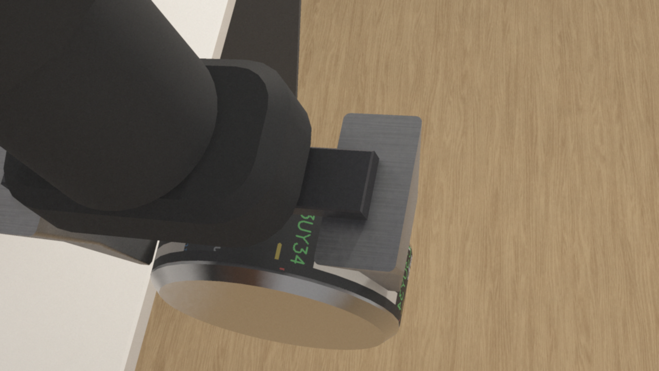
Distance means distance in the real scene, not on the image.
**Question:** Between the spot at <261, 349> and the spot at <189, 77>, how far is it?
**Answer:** Straight-line distance, the spot at <189, 77> to the spot at <261, 349>: 50.6 inches.

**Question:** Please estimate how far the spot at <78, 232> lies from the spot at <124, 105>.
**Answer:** The Euclidean distance from the spot at <78, 232> to the spot at <124, 105> measures 2.9 inches.

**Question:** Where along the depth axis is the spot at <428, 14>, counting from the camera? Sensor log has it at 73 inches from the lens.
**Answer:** Measured from the camera, the spot at <428, 14> is 73 inches away.

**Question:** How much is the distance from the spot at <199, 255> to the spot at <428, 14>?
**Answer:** Straight-line distance, the spot at <199, 255> to the spot at <428, 14>: 62.3 inches.

